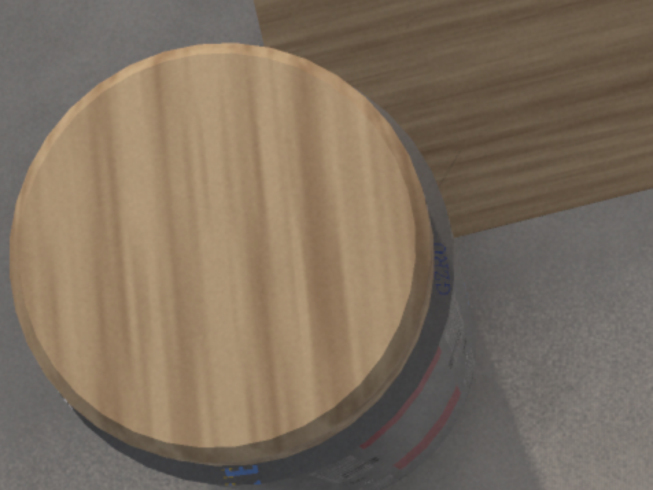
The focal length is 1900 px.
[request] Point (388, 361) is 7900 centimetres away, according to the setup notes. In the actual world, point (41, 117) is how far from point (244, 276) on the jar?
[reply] ~16.9 centimetres
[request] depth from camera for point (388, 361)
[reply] It looks closer to 26.4 centimetres, so I'd double-check that 7900 centimetres.
